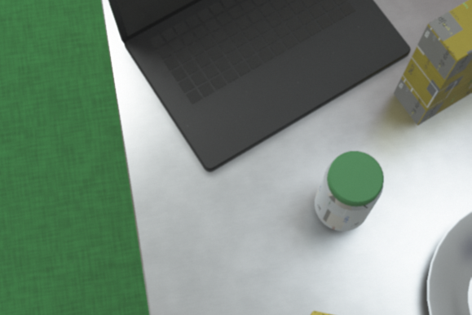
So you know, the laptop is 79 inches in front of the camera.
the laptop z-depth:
79 inches
